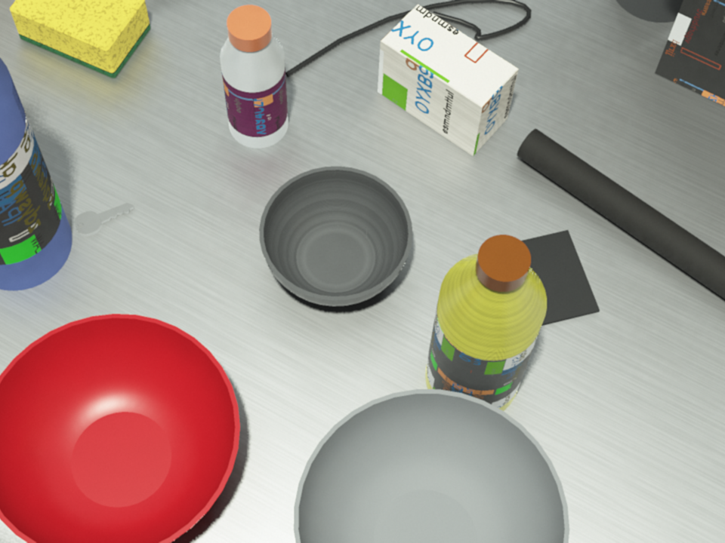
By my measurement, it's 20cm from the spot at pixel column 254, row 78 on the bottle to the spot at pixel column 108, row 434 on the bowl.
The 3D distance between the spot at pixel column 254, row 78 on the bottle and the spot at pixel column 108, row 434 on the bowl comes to 20cm.
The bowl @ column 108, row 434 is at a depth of 61.7cm.
